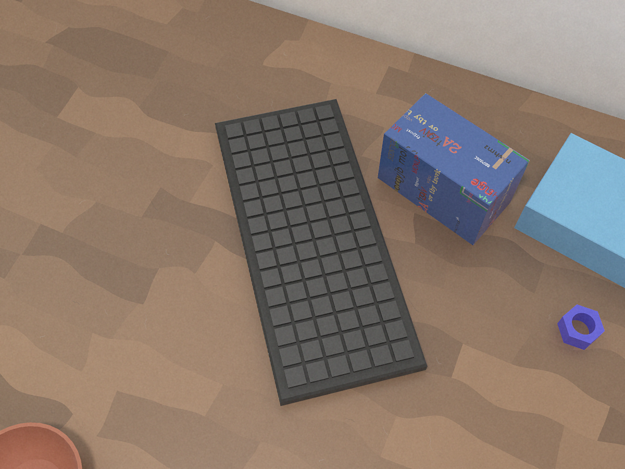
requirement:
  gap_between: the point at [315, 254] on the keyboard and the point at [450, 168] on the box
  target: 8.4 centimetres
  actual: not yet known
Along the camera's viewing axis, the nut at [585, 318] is 64.8 centimetres out.
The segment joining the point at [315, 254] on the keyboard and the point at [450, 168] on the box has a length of 14.4 centimetres.
